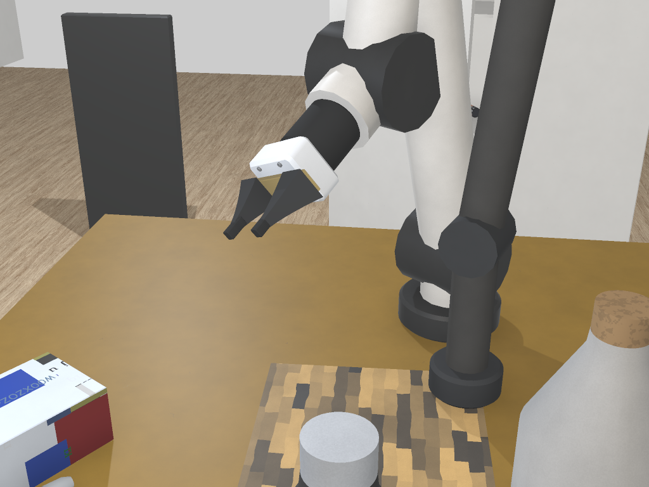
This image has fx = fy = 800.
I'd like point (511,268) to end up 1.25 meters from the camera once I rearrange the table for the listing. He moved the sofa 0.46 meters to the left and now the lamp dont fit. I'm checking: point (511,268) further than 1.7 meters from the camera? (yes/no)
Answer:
no
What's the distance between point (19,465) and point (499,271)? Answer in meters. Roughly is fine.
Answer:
0.56
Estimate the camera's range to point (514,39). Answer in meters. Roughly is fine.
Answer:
0.67
